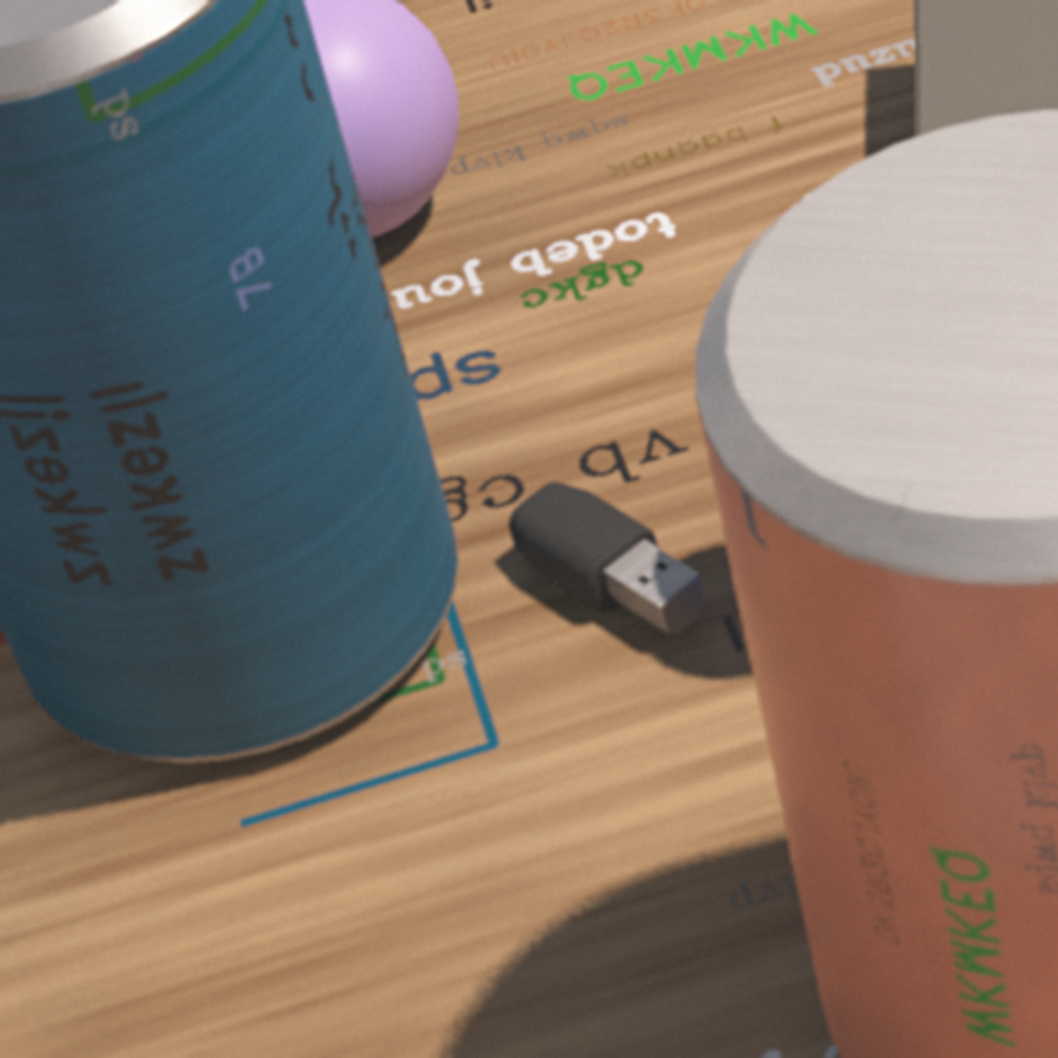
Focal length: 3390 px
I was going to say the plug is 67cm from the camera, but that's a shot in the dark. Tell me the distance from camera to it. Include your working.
Real span: about 1.4 cm
Opposite edges: (582, 601), (634, 519)
Span in the image = sqrt((634 - 582)^2 + (601 - 519)^2) = 97 px
Depth = focal length * real span / span in the image = 3390 * 1.4 / 97 = 48.9 cm
